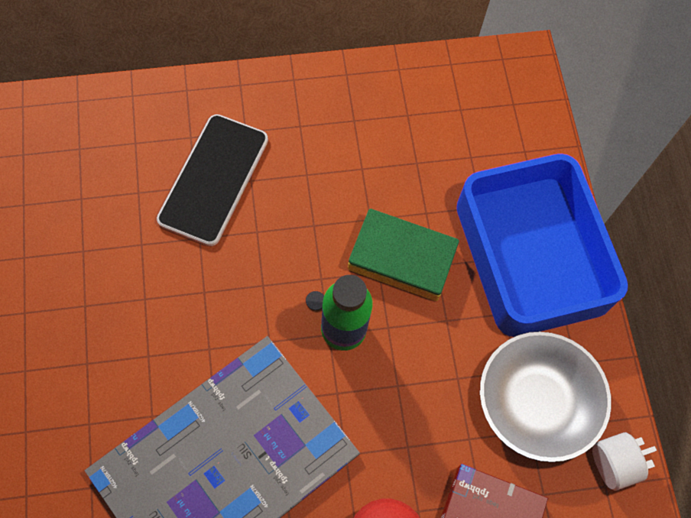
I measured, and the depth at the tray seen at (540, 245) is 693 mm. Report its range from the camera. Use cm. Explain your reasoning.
Distance from the camera = 69.3 cm (your figure)
There's nothing to calculate: the depth is 69.3 cm.
